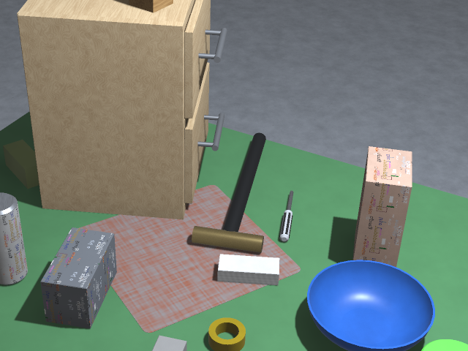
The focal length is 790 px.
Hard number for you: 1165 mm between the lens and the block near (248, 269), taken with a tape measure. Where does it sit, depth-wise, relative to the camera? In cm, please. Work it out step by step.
Depth = 116.5 cm, as given
Answer: 116.5 cm
